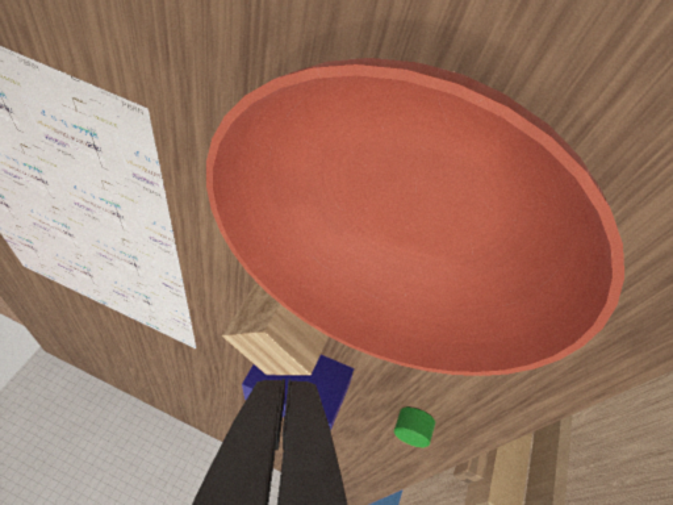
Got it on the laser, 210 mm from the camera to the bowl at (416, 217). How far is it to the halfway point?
105 mm.

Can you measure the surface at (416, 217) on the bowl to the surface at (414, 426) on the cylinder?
Around 213 mm.

